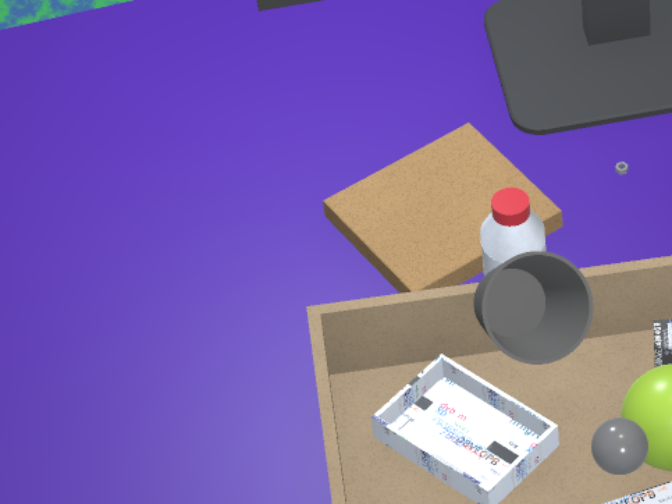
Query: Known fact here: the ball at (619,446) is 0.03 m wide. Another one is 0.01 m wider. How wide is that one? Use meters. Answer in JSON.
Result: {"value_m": 0.04}
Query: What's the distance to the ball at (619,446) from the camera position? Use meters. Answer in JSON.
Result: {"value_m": 1.6}
